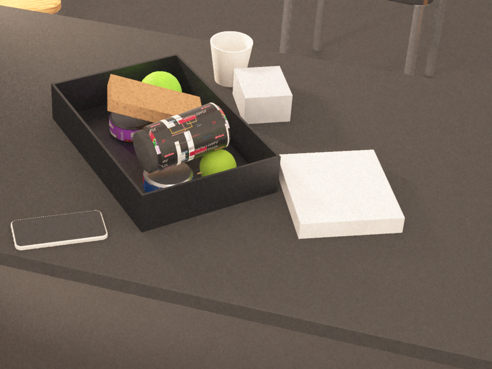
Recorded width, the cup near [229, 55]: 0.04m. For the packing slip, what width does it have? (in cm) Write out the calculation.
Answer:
Real span: about 4.0 cm (your figure)
There's nothing to calculate: the width is 4.0 cm.
